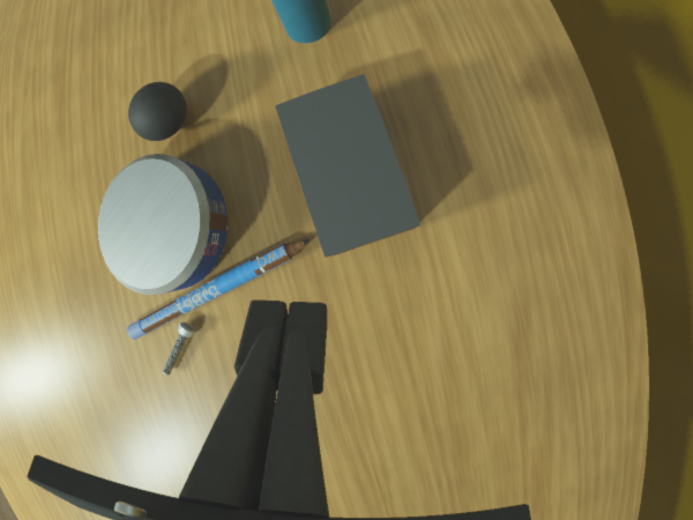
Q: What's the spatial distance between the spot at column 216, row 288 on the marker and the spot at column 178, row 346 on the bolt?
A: Approx. 5.1 centimetres.
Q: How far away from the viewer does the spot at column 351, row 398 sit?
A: Approx. 22.5 centimetres.
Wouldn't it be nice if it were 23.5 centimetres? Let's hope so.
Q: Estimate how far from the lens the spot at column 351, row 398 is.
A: Approx. 22.5 centimetres.
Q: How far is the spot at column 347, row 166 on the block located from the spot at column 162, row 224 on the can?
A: Approx. 10.9 centimetres.
